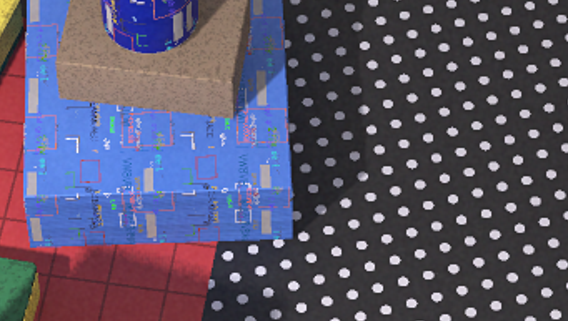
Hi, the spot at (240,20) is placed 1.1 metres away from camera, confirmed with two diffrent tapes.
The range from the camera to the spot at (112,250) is 1.1 metres.
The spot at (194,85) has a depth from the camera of 1.1 metres.
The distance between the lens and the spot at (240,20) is 1.1 metres.
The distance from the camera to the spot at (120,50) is 1.1 metres.
